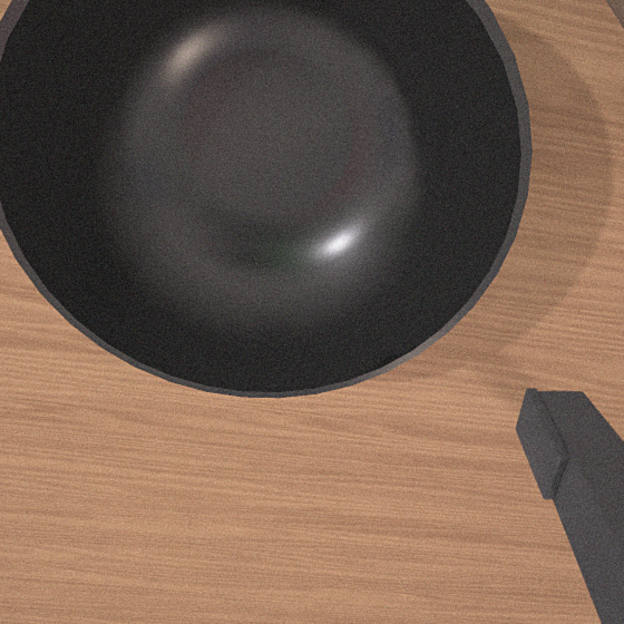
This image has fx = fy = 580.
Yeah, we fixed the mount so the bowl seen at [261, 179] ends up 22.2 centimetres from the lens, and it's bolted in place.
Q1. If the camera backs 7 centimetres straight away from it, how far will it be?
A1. 29.2 centimetres

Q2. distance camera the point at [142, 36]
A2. About 18 centimetres

